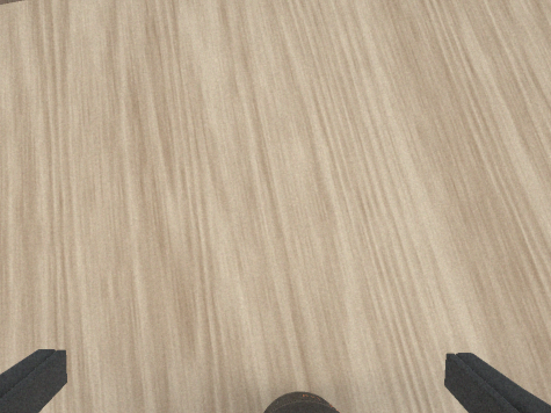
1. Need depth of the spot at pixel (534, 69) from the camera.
Roughly 367 mm.
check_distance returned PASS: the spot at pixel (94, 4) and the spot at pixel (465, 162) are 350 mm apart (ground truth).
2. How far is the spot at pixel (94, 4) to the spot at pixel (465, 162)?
I get 350 mm.
